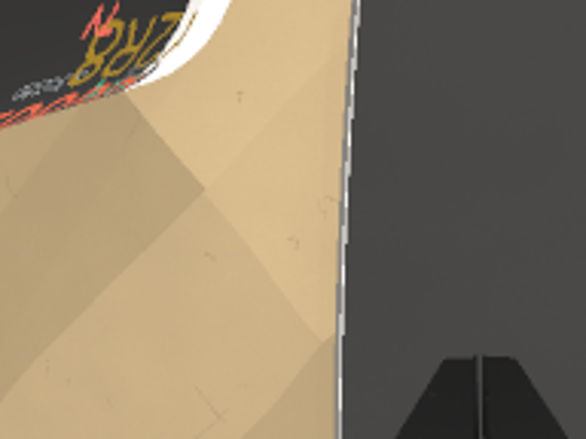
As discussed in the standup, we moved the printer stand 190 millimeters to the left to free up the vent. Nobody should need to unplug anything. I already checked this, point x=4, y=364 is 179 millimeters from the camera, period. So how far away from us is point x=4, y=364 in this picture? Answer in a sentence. Along the camera's viewing axis, point x=4, y=364 is 179 millimeters out.
